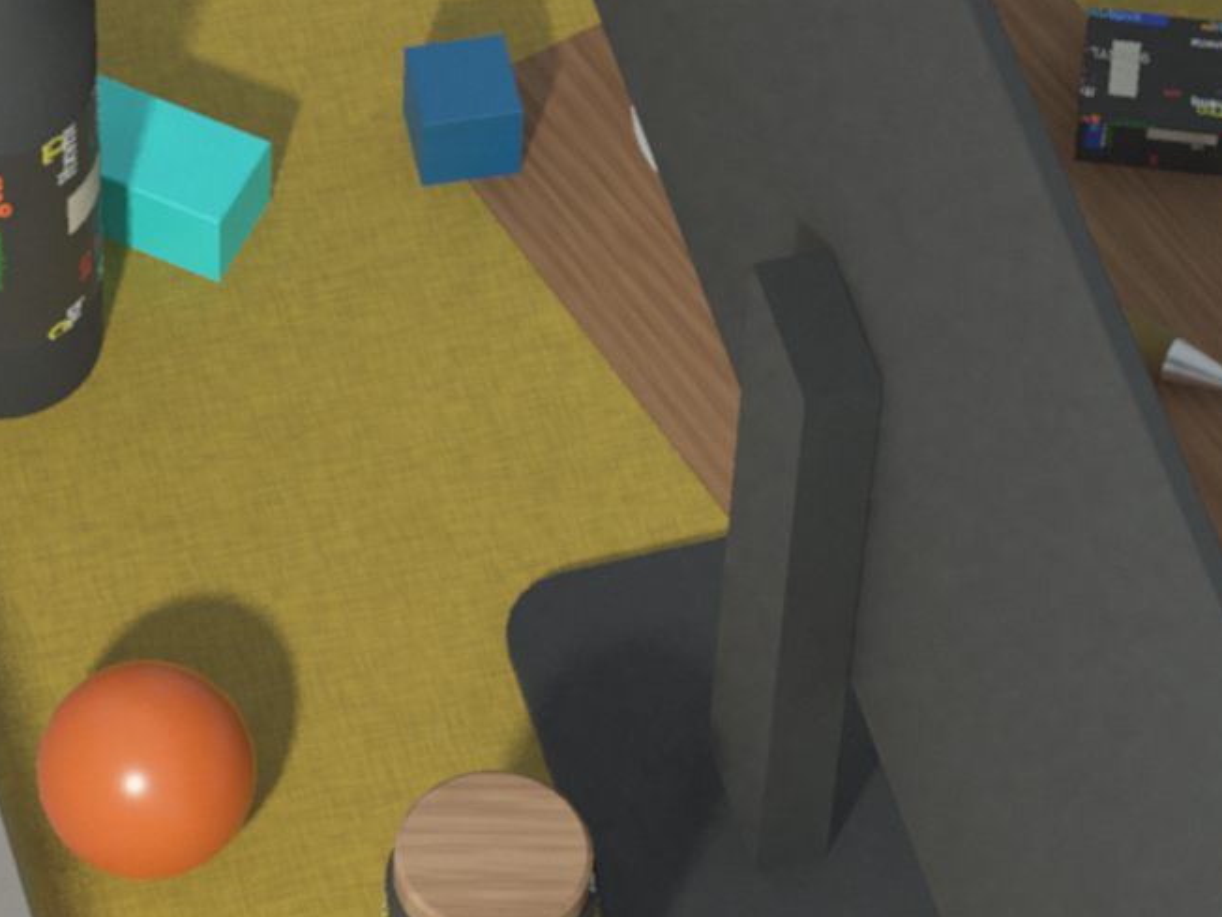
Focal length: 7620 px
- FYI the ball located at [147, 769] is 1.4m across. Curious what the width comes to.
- I think there's been a mix-up: it looks like 0.07m, not 1.4m.
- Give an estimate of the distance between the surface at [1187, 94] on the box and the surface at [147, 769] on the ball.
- 0.49m.
